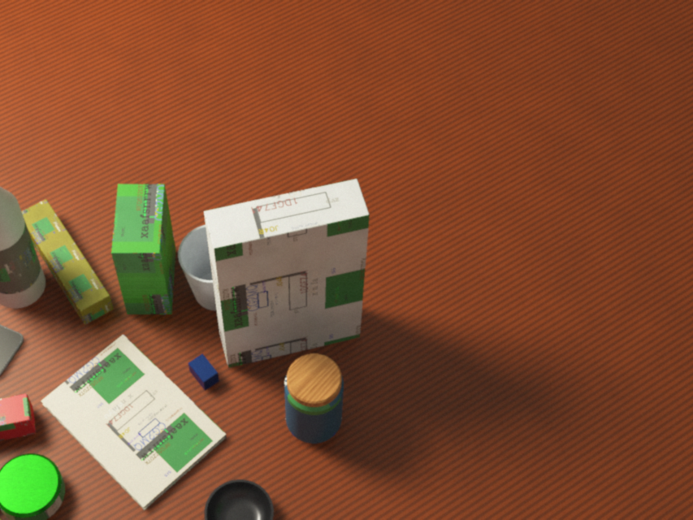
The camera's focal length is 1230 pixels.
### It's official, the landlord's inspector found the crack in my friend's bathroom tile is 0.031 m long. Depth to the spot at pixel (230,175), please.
1.84 m, roughly.

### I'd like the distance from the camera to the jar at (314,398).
It's about 1.51 m away.

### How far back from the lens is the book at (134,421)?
I'd estimate 1.61 m.

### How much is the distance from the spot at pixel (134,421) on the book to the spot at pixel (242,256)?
About 0.32 m.

